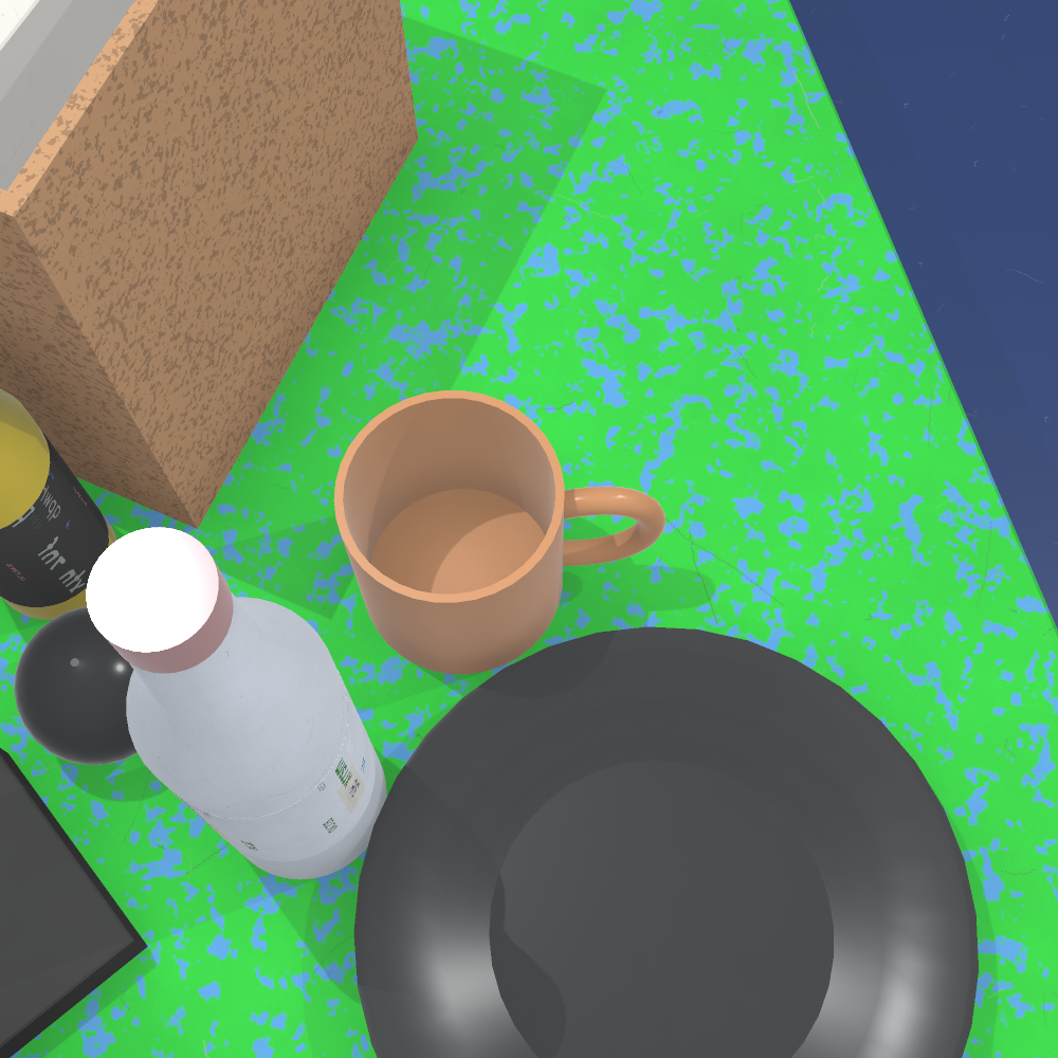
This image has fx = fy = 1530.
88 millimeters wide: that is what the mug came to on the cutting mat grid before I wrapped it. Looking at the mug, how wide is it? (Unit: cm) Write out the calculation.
Actual size = 8.8 cm, as given
Answer: 8.8 cm
